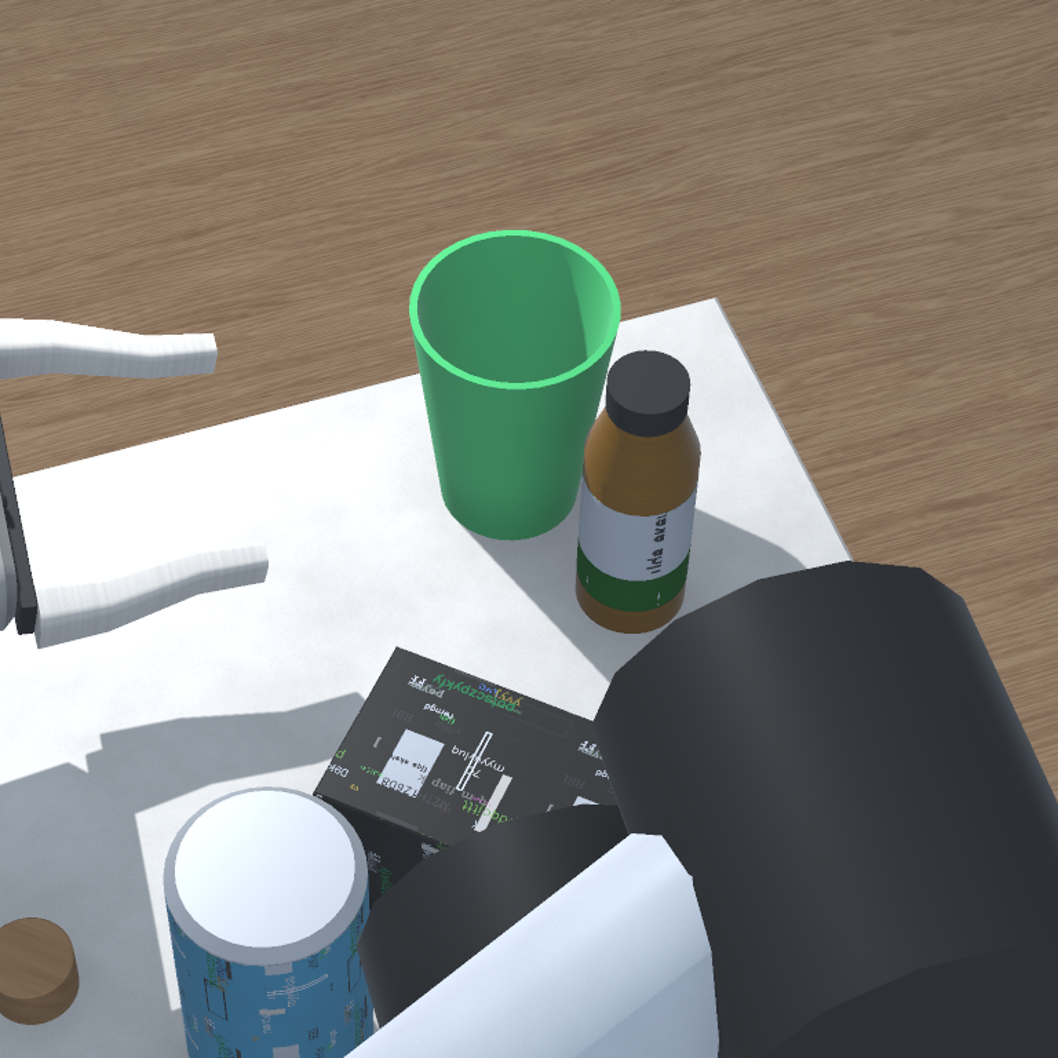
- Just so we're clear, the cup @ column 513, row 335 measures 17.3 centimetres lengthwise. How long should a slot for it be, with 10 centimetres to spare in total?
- It works out to 27.3 centimetres.
